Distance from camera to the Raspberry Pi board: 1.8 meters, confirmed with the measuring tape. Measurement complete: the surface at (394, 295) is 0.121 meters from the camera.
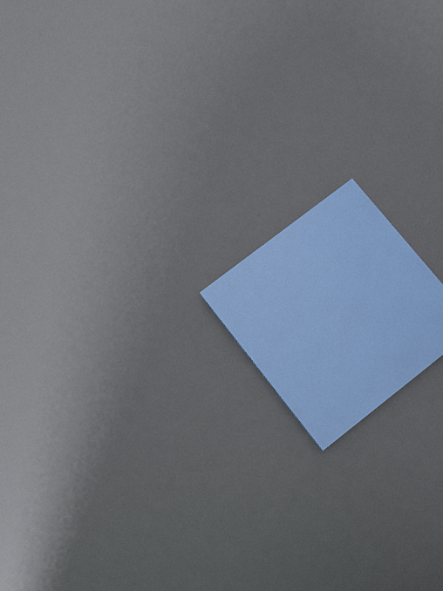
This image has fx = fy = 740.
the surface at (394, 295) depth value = 0.121 meters
